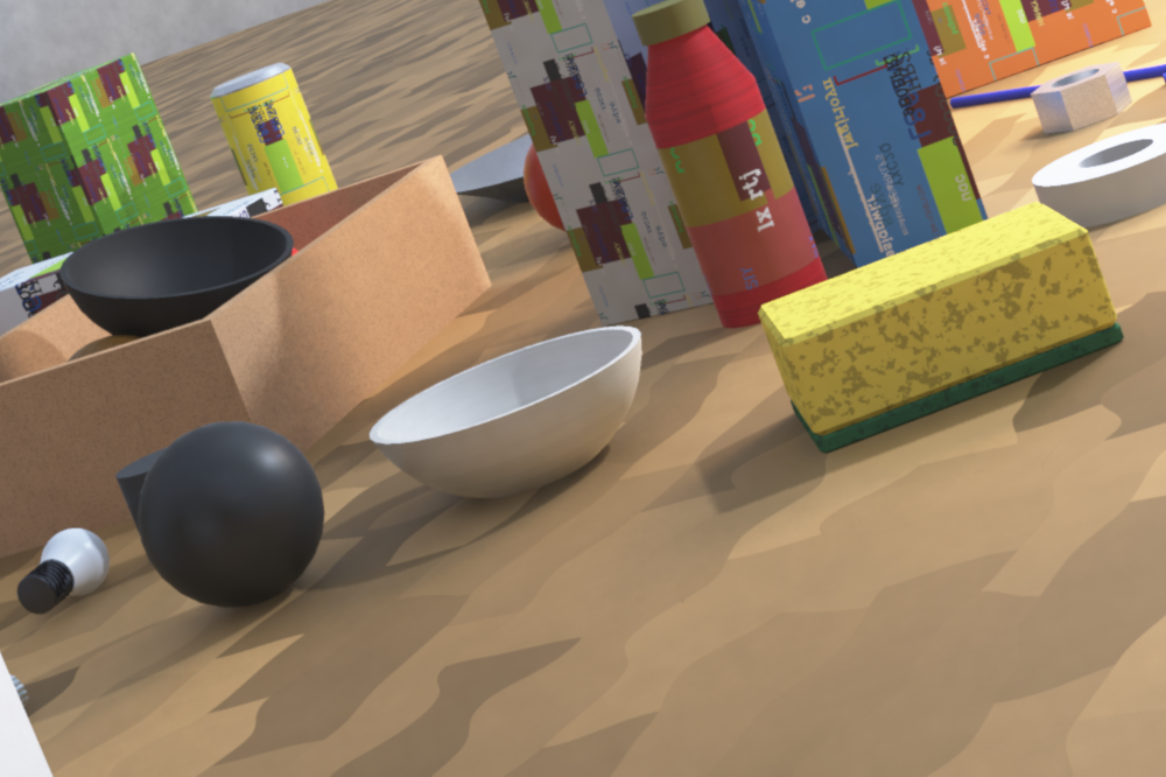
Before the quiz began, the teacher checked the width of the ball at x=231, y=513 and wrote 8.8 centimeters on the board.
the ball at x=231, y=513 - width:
8.8 centimeters
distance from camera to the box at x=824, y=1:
155.9 centimeters
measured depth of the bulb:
147.3 centimeters
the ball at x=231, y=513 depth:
130 centimeters
